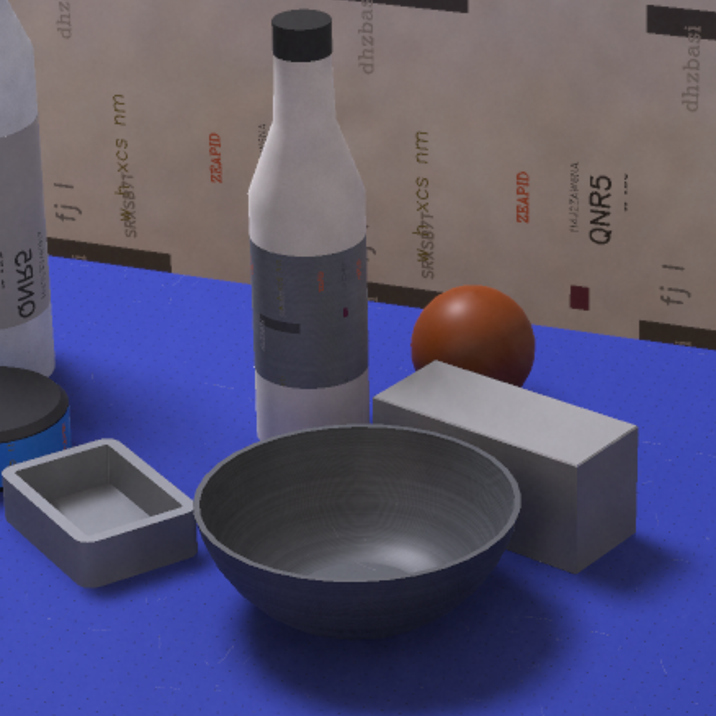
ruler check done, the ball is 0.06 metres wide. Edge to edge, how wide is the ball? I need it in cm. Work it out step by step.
True size ≈ 6.0 cm (from the question)
There's nothing to calculate: the width is 6.0 cm.
